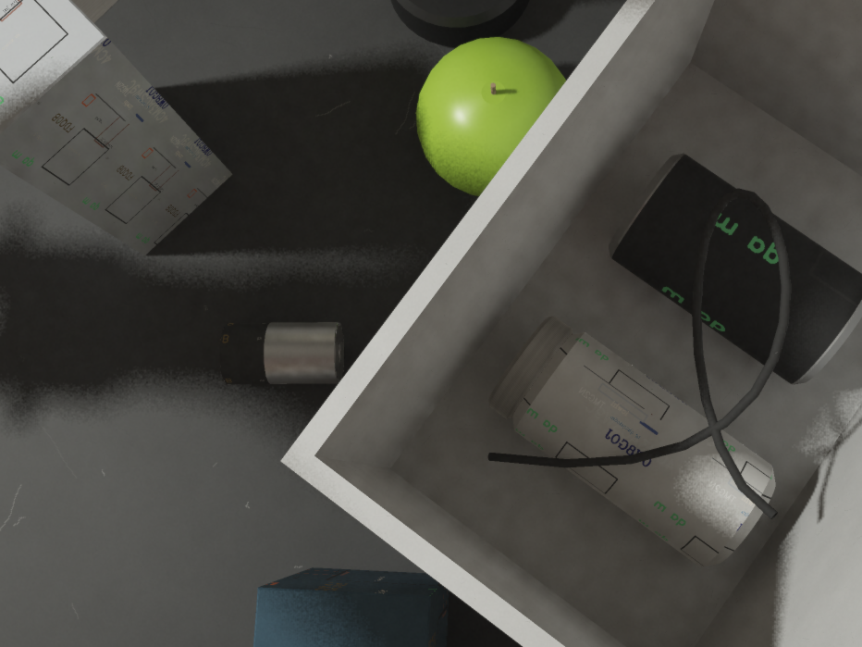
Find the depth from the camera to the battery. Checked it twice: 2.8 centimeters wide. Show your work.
Actual size = 2.8 cm (from the question)
Edges: (281, 323), (281, 383)
Size in pixels = 383 - 323 = 60 px
Focal length ≈ 1090 px
Distance = focal length × actual size / size in pixels = 1090 × 2.8 / 60 = 50.9 cm
